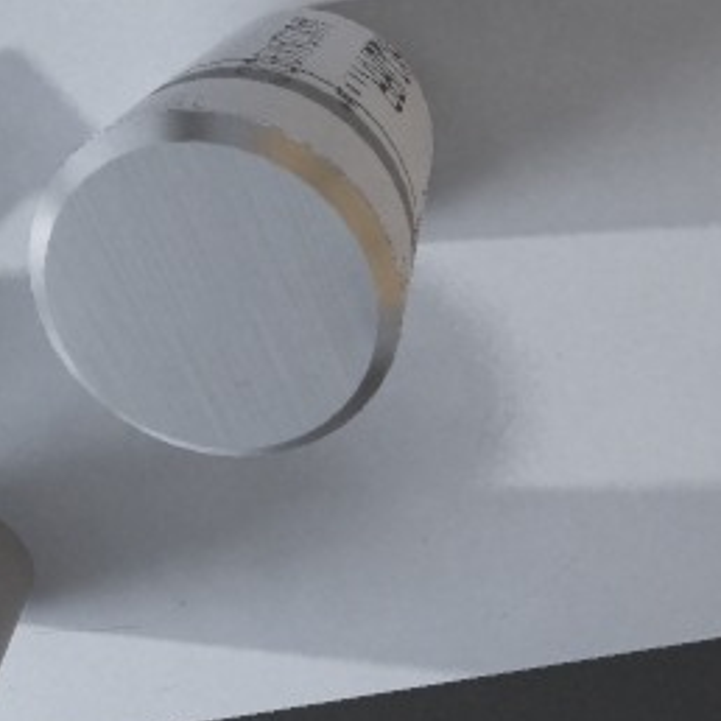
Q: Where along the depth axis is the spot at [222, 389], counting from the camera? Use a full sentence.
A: The spot at [222, 389] is at a depth of 19.2 centimeters.
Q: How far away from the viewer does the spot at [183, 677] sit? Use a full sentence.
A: The camera is separated from the spot at [183, 677] by 39.1 centimeters.
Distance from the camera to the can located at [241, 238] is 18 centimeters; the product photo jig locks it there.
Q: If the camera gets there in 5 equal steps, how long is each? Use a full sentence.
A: Going by the figure you gave, it's 3.6 centimeters.
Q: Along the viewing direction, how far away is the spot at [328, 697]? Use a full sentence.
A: Along the camera's viewing axis, the spot at [328, 697] is 39.3 centimeters out.
